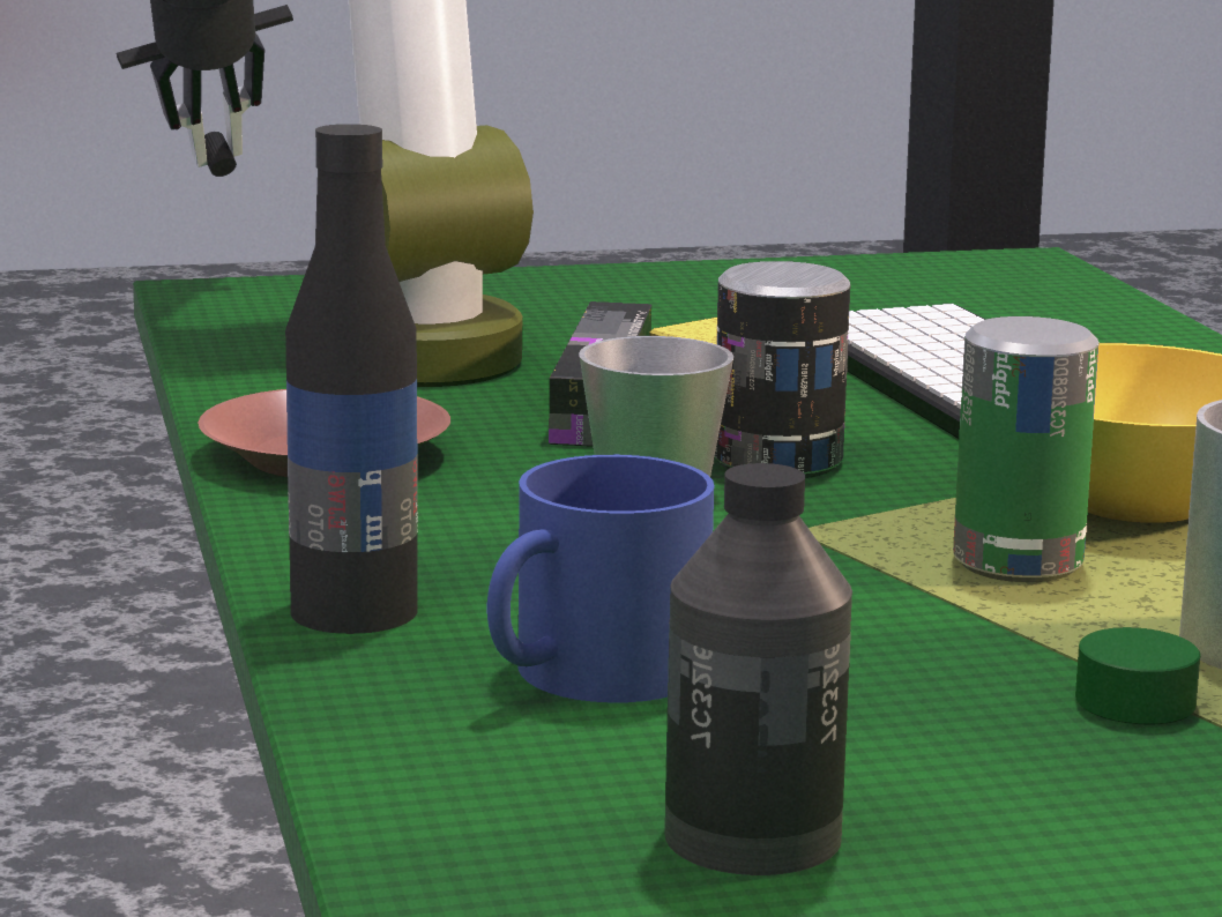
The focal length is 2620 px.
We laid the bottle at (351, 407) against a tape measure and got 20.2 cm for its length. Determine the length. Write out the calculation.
Physical span ≈ 20.2 cm, as given
No estimate is needed, so the answer is 20.2 cm.
